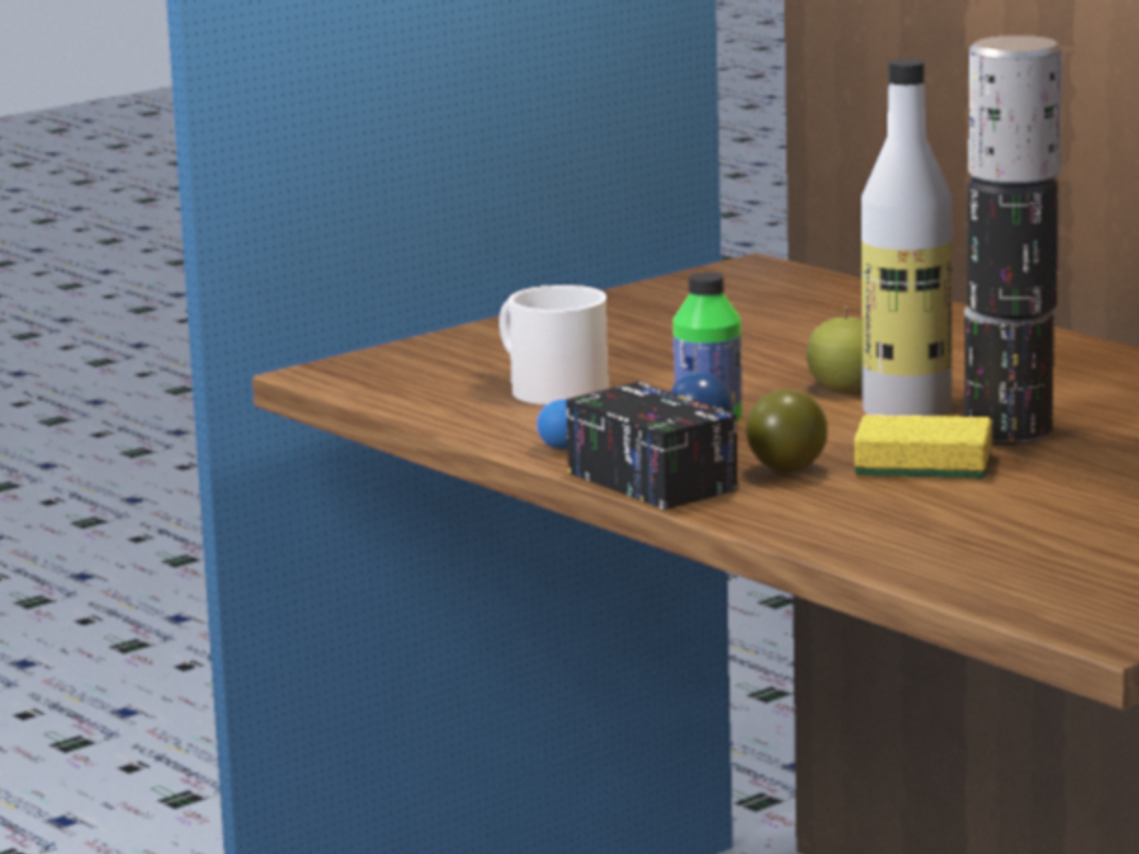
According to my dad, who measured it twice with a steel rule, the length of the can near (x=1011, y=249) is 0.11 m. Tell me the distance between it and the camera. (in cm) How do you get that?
True size = 11.0 cm (as stated)
Opposite edges: (1012, 186), (1012, 318)
Size in the image = 318 − 186 = 132 px
Focal length ≈ 3490 px
Distance = focal length × true size ÷ size in the image = 3490 × 11.0 ÷ 132 = 290.8 cm
